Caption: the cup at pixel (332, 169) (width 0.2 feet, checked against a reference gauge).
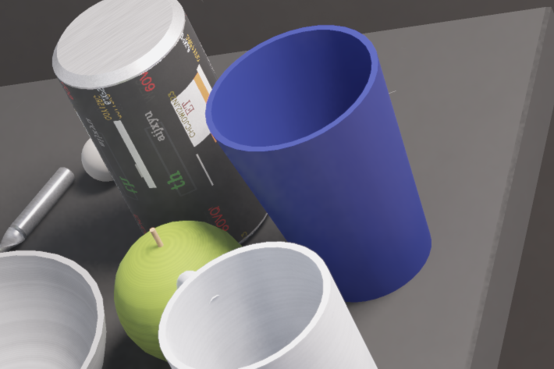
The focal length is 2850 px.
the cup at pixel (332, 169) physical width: 0.2 feet
